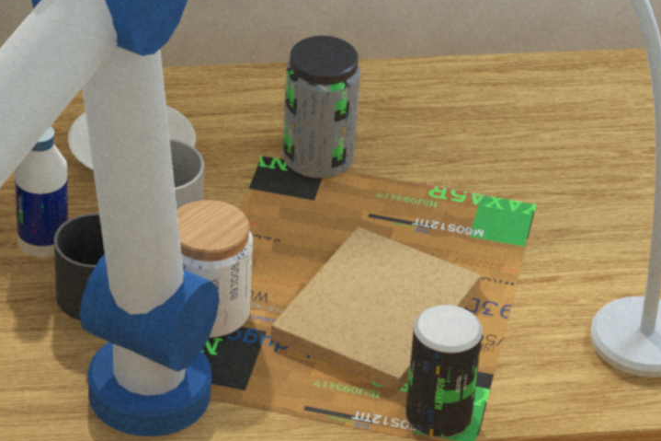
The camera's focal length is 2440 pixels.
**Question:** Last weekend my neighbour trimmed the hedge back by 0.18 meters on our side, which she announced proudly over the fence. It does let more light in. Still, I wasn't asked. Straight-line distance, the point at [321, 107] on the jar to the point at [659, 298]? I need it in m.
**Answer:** 0.42 meters

